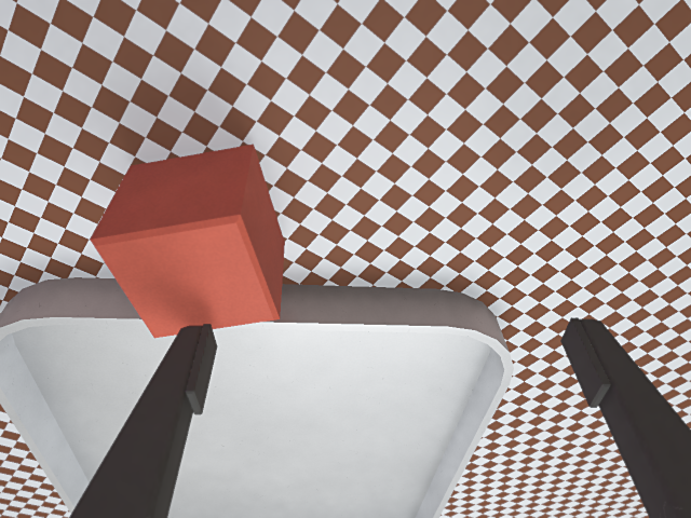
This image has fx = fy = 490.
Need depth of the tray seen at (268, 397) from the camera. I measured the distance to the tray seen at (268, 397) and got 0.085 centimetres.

It looks closer to 24 centimetres, so I'd double-check that 0.085 centimetres.

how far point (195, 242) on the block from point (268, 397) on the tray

Approx. 13 centimetres

